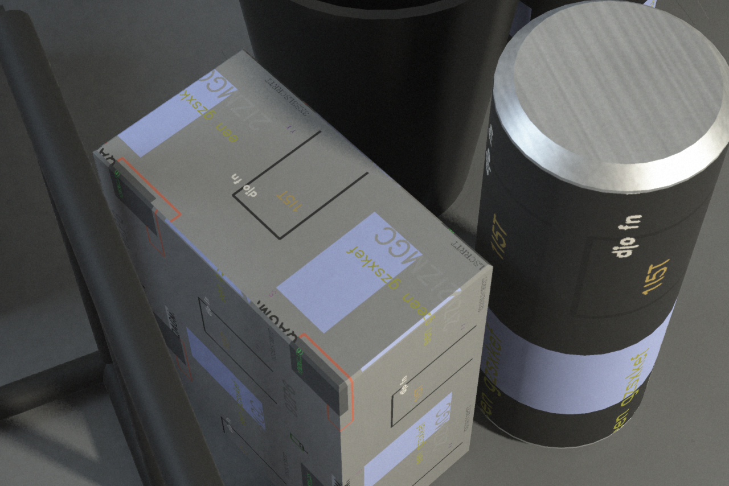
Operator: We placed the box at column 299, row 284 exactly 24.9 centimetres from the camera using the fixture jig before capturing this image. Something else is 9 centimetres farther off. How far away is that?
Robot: 33.9 centimetres
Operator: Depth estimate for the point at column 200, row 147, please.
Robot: 26.5 centimetres
